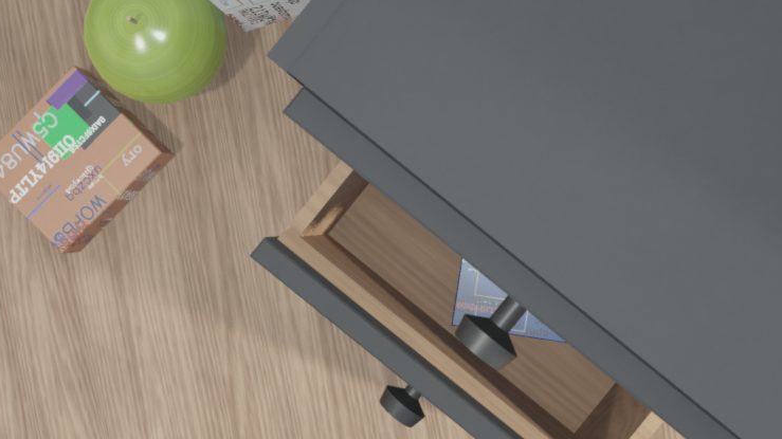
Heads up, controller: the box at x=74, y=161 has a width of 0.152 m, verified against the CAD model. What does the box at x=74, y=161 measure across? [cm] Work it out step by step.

True span ≈ 15.2 cm, as given
Answer: 15.2 cm
